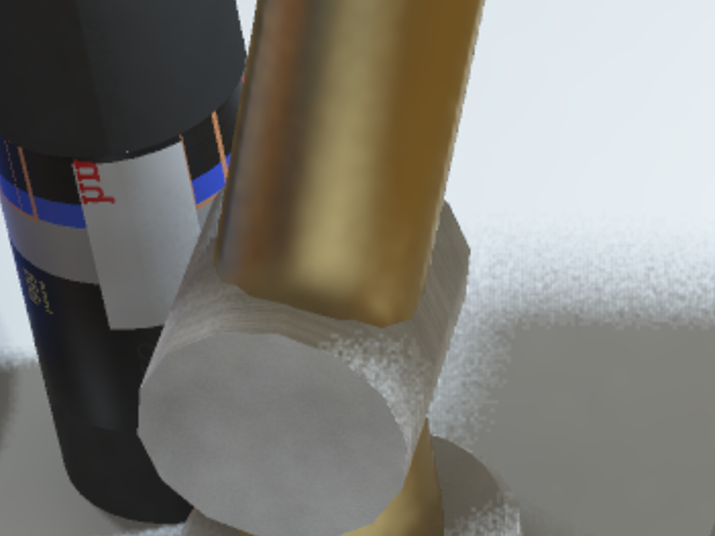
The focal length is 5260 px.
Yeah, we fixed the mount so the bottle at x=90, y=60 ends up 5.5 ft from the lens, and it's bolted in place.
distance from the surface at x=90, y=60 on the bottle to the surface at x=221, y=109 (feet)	0.2
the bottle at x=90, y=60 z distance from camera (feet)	5.5
